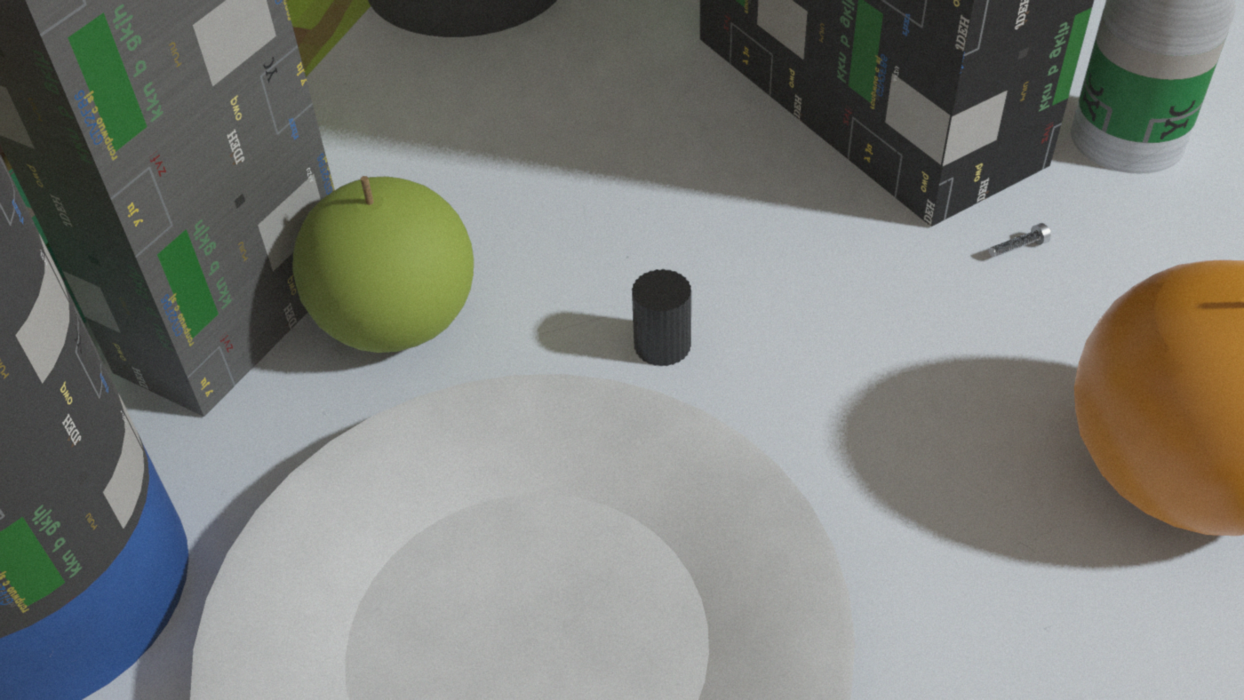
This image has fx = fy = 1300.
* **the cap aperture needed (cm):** 1.9
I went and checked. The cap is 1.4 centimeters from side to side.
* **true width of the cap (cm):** 1.4
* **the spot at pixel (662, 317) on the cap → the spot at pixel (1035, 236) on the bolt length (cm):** 10.9
